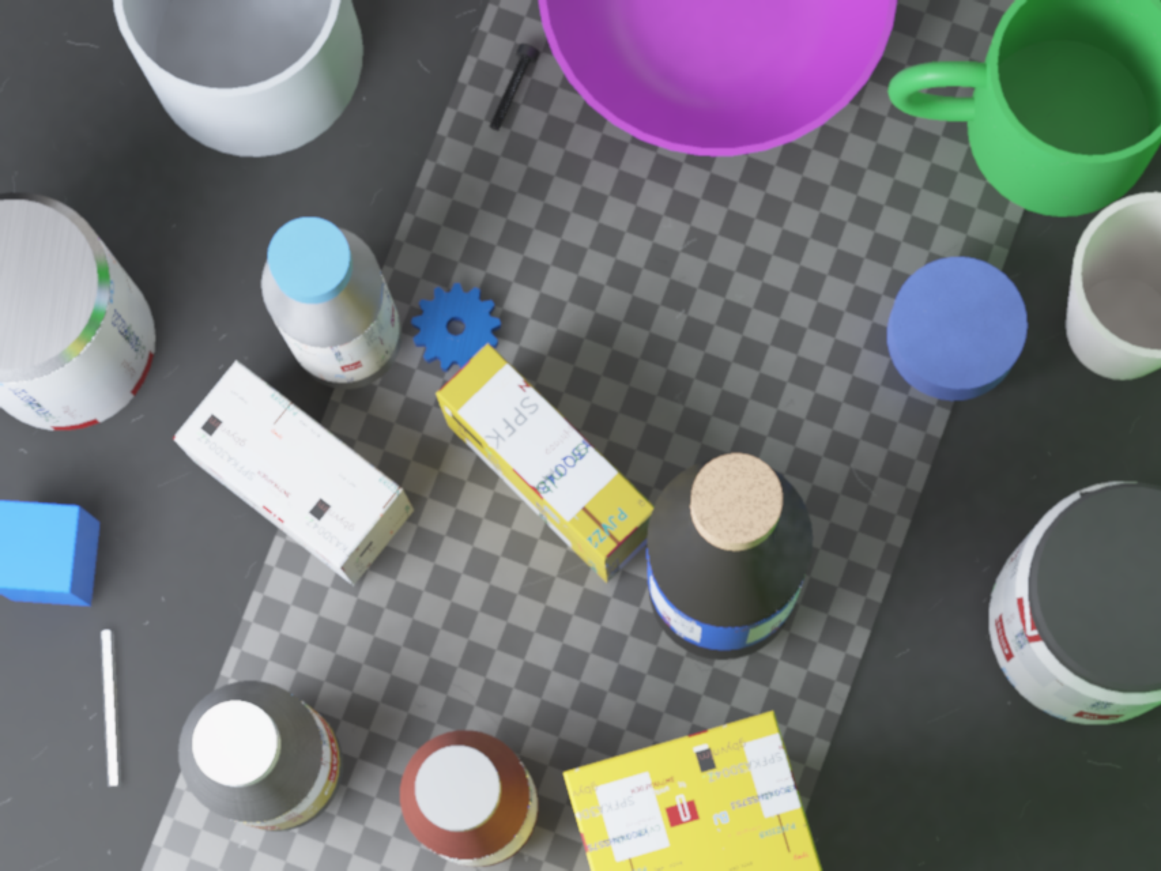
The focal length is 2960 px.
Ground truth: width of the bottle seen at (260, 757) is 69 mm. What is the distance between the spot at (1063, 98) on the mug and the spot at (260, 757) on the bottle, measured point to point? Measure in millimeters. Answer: 593 mm
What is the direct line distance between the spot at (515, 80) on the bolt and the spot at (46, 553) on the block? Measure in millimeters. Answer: 372 mm
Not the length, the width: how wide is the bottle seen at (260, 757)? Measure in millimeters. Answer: 69 mm
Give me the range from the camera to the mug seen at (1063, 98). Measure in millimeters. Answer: 1670 mm
